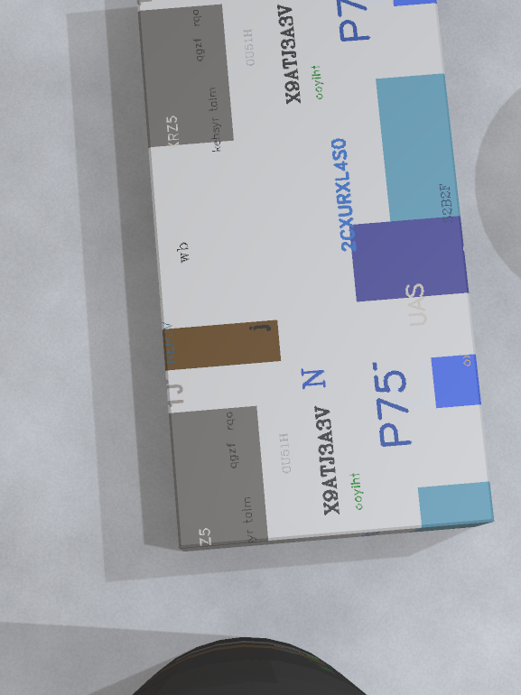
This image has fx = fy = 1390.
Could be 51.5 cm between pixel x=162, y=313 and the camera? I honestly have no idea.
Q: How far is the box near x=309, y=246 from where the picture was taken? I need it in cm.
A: 43.3 centimeters
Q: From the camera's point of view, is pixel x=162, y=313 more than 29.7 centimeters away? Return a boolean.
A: true
